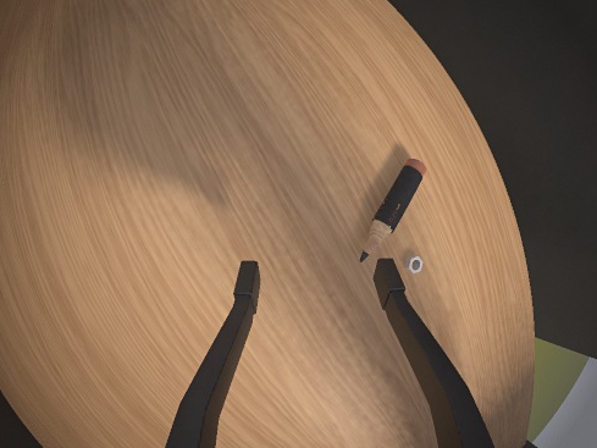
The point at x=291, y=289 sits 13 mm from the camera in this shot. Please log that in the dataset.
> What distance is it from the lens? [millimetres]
Roughly 176 mm. The 13 mm figure must have the wrong number or unit.
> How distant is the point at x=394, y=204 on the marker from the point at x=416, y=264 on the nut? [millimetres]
59 mm
